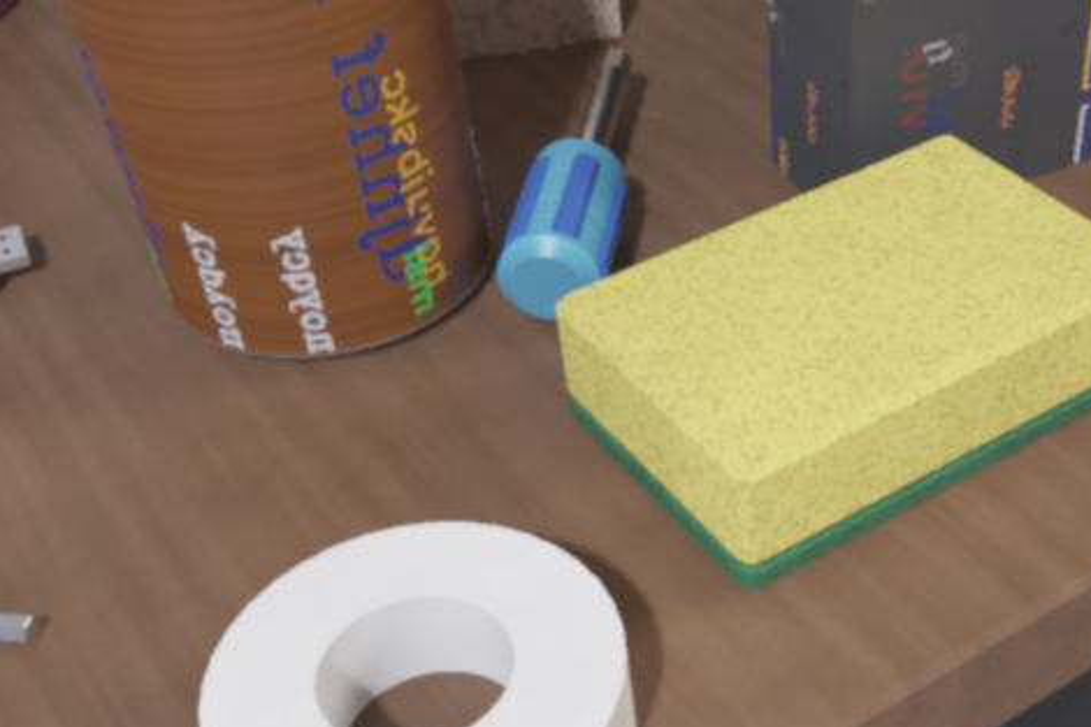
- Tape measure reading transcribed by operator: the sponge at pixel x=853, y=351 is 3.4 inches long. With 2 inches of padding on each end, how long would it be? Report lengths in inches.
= 7.4
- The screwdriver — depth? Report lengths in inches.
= 10.7
